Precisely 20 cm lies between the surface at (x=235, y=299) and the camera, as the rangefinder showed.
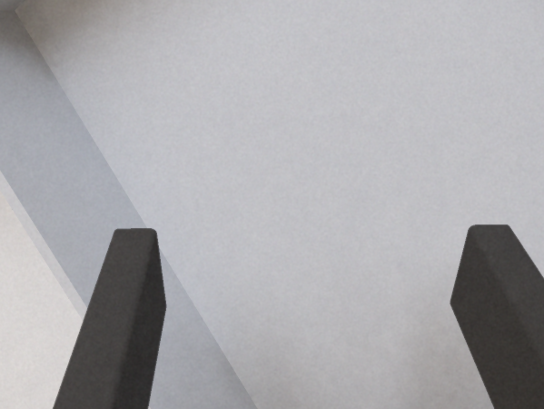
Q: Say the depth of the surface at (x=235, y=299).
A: 20 cm
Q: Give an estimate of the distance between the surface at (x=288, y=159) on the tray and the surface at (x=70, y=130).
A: 8 cm
